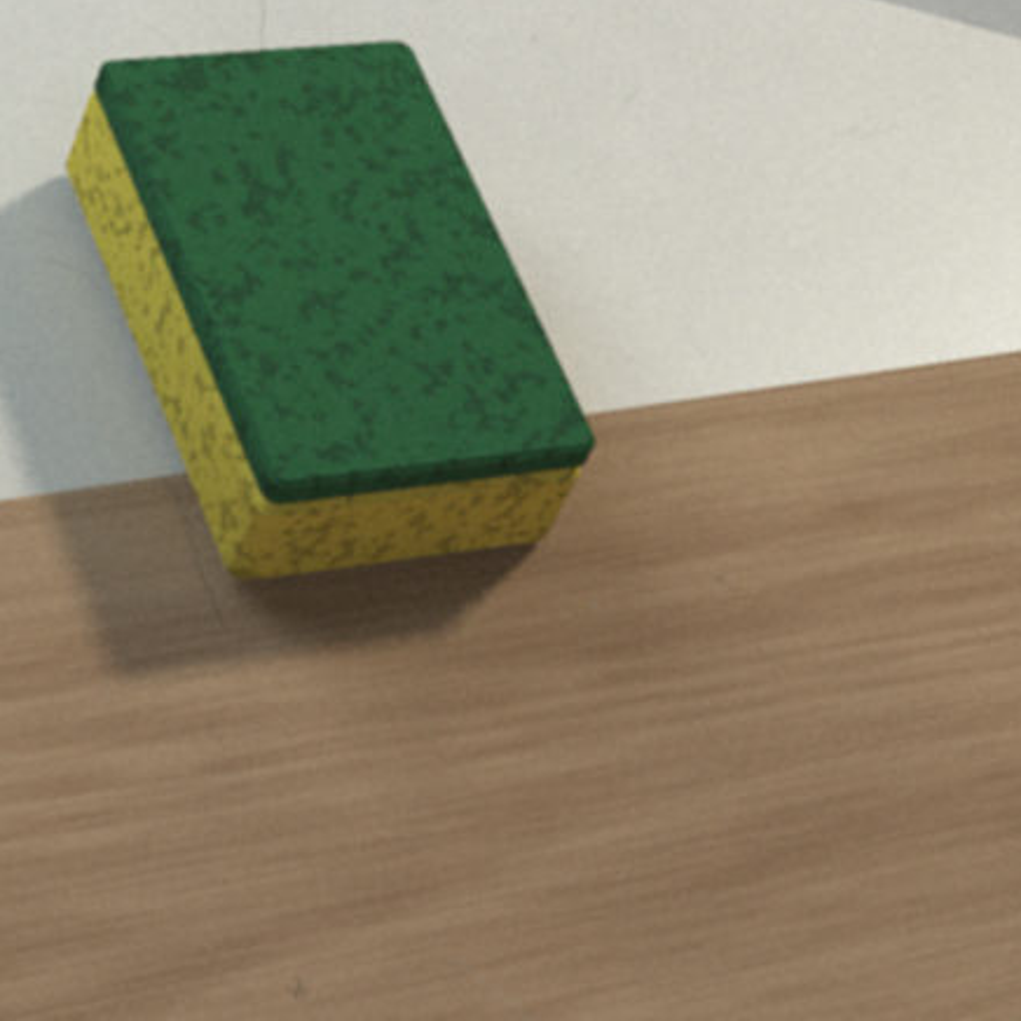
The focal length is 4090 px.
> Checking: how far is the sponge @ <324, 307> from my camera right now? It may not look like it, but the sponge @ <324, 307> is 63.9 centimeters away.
63.9 centimeters
